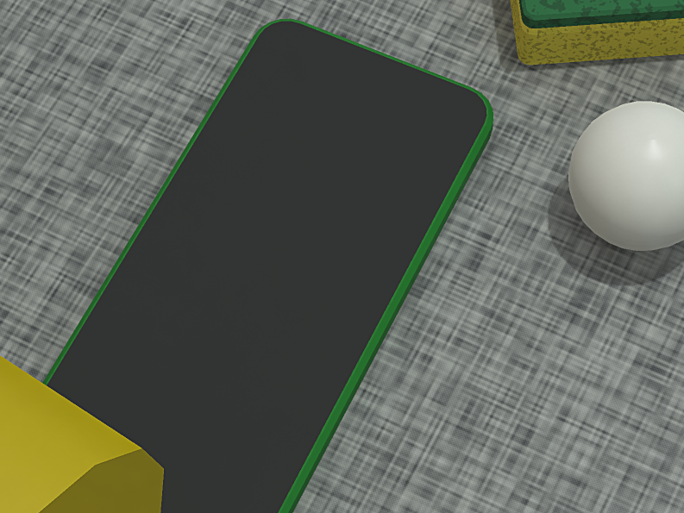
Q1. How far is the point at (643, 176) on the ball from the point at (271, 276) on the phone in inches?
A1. 4 in.

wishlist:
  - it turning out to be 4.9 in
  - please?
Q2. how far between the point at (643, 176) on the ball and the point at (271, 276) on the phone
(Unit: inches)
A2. 4 in.

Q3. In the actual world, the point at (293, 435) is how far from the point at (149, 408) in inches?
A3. 1.5 in.

